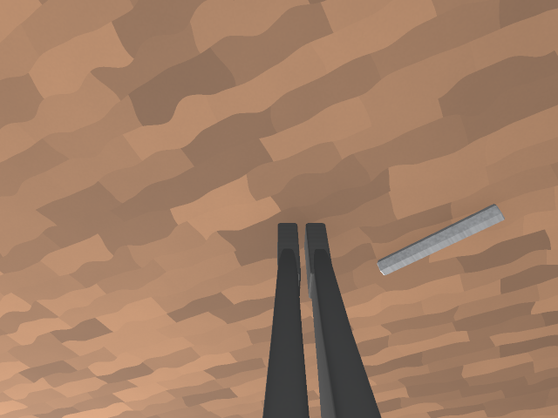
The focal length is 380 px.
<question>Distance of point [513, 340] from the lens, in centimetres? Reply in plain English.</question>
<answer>The distance between the lens and point [513, 340] is 19 centimeters.</answer>
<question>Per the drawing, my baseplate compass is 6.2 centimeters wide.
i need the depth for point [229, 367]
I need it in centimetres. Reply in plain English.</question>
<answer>Relative to the camera, point [229, 367] sits at a depth of 21.4 centimeters.</answer>
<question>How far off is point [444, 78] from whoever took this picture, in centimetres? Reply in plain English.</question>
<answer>The depth of point [444, 78] is 11.6 centimeters.</answer>
